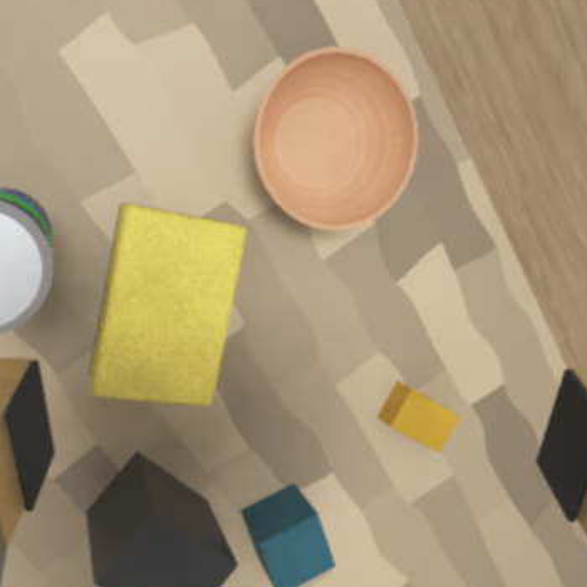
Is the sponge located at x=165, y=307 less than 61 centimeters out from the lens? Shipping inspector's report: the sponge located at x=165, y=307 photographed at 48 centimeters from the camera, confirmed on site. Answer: Yes
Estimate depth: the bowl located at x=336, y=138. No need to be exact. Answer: Depth: 55 centimeters.
